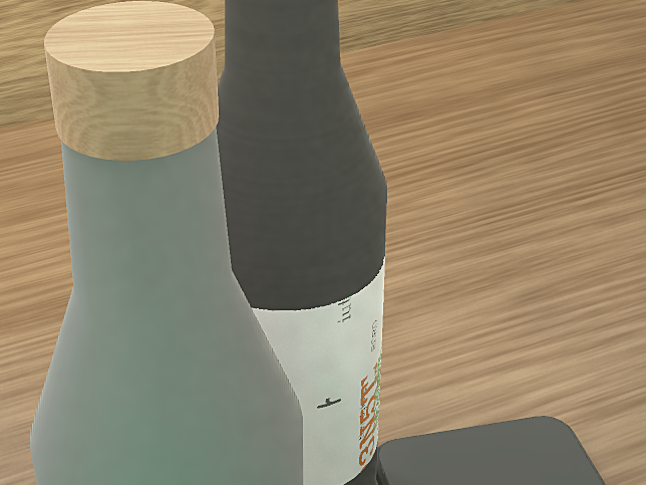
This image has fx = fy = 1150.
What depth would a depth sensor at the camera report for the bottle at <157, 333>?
21.8 cm.
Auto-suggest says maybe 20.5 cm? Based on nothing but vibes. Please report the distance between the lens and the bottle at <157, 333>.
I'd estimate 21.8 cm.
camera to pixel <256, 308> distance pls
That's 32.6 cm.
